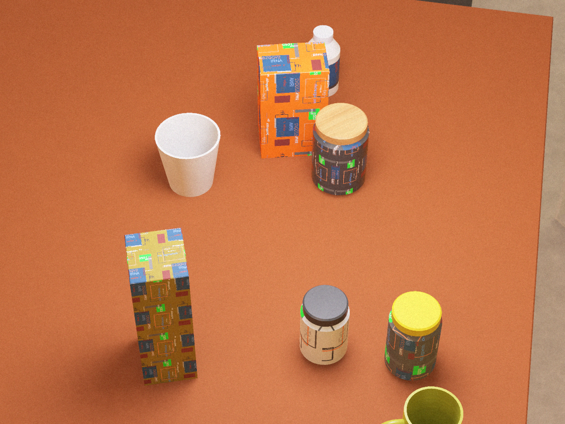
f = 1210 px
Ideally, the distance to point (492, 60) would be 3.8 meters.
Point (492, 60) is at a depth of 1.92 meters.
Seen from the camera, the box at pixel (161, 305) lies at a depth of 1.4 meters.
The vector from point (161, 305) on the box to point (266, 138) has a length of 0.42 meters.
